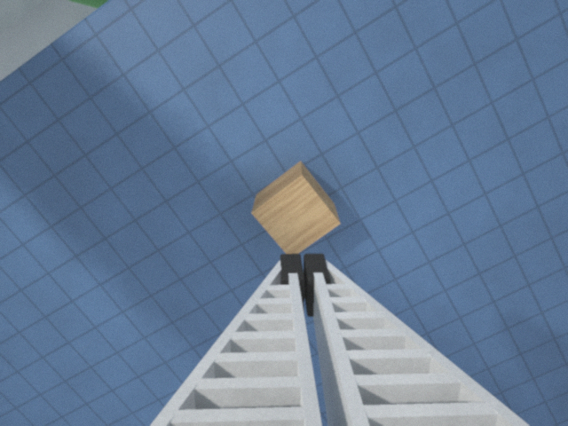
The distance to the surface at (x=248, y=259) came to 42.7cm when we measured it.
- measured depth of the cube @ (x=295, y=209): 35.4cm
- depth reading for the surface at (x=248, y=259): 42.7cm
